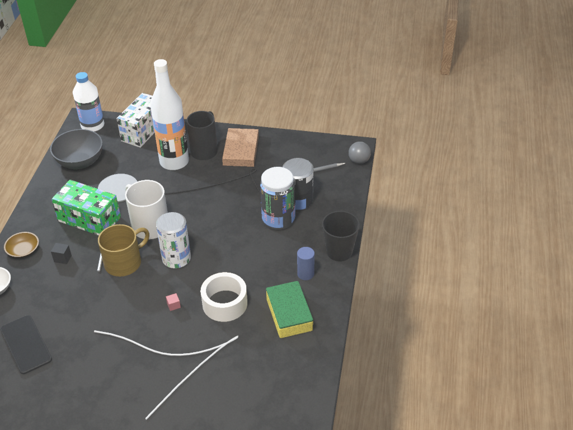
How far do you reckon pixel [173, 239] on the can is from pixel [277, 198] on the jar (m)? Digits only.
0.26
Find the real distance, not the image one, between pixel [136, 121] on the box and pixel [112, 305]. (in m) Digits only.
0.55
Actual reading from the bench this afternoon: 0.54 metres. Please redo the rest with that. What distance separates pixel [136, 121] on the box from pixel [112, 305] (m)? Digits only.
0.54
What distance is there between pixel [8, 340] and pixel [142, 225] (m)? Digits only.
0.39
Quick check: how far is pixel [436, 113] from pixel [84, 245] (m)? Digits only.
1.84
